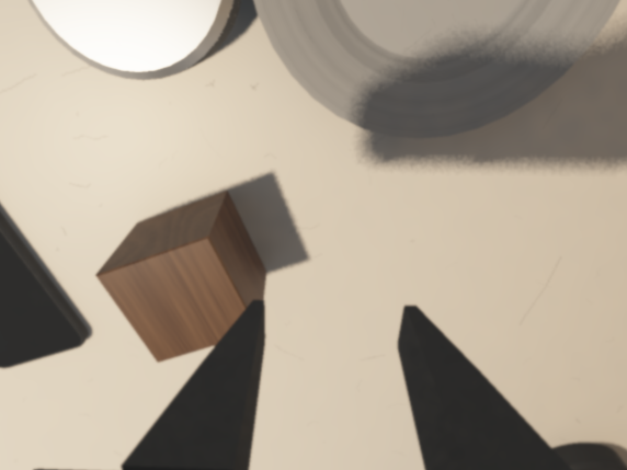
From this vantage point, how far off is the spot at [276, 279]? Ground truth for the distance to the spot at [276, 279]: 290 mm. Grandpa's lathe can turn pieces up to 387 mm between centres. No need to estimate: it's 290 mm.
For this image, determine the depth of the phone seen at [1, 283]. 272 mm from the camera.
